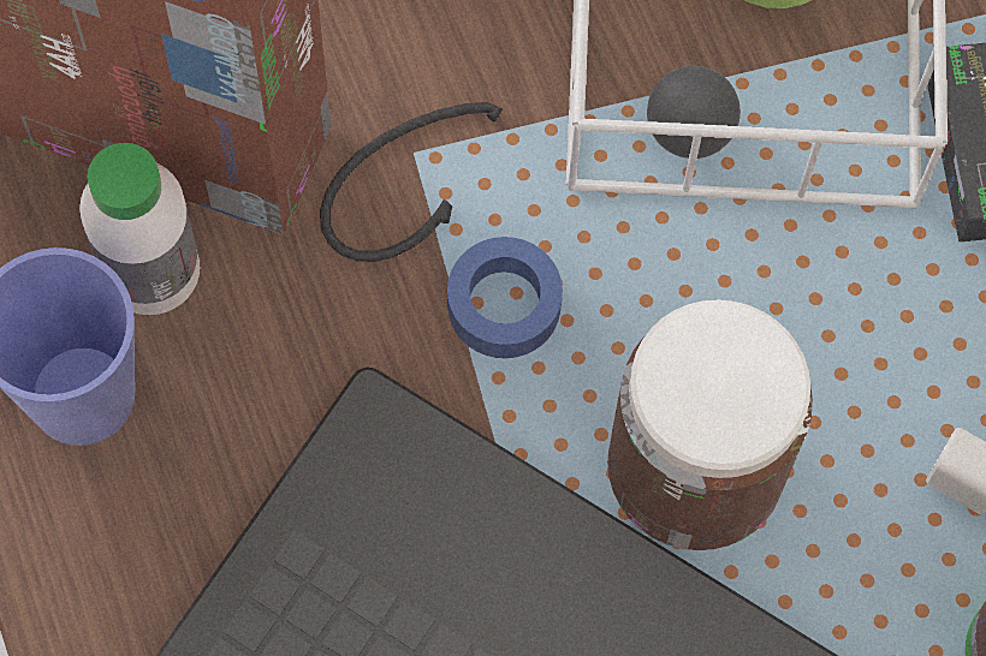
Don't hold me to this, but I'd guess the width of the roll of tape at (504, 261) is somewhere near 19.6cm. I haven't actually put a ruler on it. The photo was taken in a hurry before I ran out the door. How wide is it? roughly 5.1cm
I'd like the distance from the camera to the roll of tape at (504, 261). Around 116.1cm.
